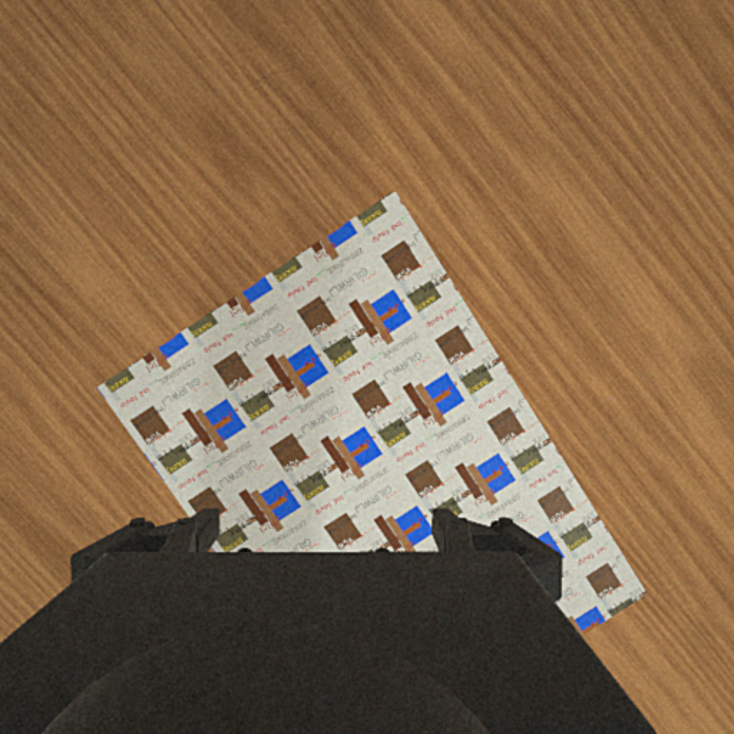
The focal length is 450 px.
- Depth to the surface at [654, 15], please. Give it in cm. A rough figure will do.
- 26 centimeters
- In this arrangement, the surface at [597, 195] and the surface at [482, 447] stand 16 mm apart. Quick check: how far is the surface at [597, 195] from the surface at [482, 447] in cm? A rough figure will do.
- I think there's been a mix-up: it looks like 16 centimeters, not 16 mm.
